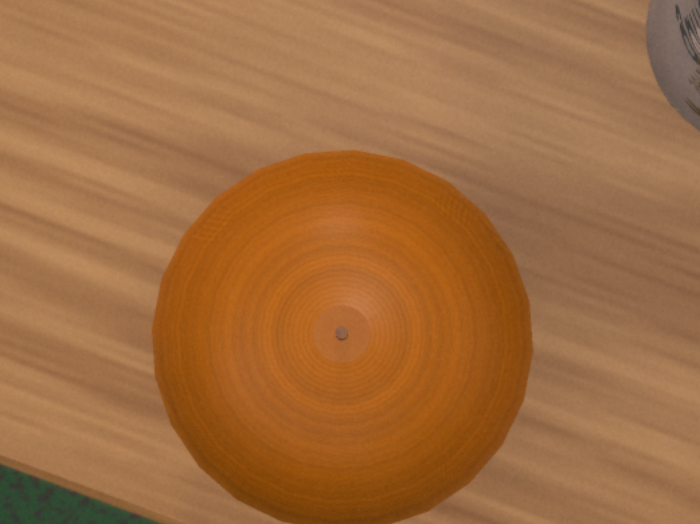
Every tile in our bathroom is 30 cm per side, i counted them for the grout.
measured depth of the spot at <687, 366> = 68 cm
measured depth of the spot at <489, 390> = 62 cm
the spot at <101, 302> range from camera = 68 cm
